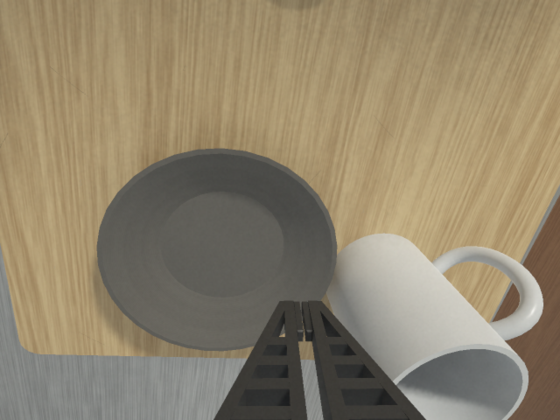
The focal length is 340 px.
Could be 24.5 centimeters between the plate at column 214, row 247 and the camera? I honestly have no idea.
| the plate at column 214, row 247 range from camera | 23 centimeters |
